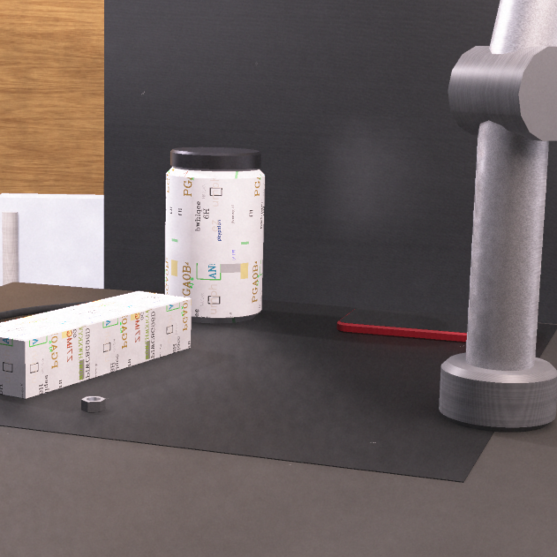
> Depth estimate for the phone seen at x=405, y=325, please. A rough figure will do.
About 104 centimetres from the camera.
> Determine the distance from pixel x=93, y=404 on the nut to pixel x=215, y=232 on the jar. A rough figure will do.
approx 29 centimetres
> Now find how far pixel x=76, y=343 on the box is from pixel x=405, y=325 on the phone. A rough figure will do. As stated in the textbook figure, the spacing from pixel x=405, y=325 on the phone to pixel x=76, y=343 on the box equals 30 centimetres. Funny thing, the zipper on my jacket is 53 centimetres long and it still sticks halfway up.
Straight line: 30 centimetres.
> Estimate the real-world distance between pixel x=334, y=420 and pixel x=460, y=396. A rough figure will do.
Straight line: 8 centimetres.
